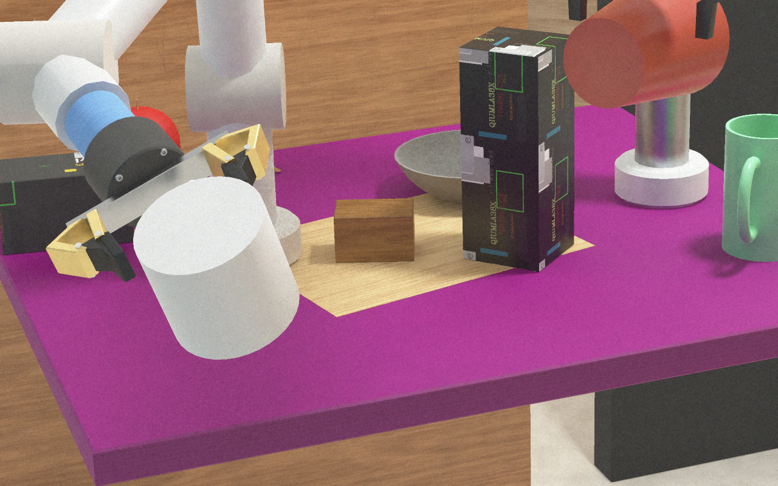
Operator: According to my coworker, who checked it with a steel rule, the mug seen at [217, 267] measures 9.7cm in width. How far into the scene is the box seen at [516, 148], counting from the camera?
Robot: 195.7cm
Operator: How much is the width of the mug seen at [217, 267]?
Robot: 9.7cm
